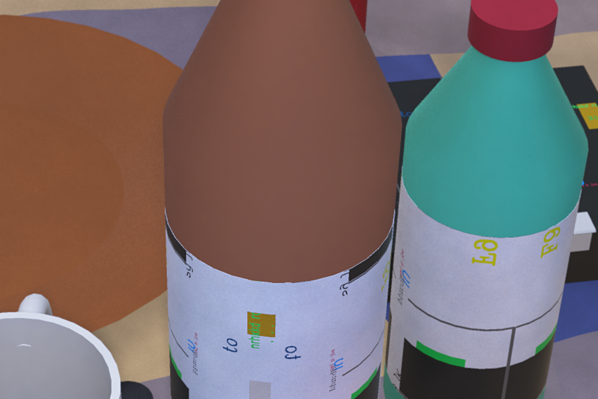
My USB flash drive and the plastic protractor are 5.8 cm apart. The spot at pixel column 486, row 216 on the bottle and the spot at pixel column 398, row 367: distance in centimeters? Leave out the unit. 10
